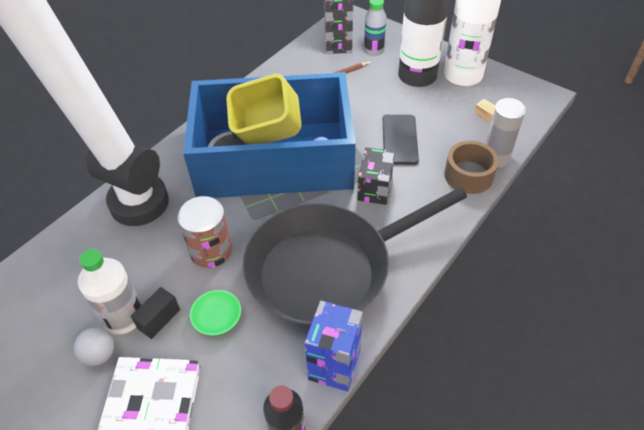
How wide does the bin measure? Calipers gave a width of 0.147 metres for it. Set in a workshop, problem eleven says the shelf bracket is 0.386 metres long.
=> 0.147 metres wide.
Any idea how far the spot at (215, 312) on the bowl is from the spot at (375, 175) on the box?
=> I get 0.419 metres.
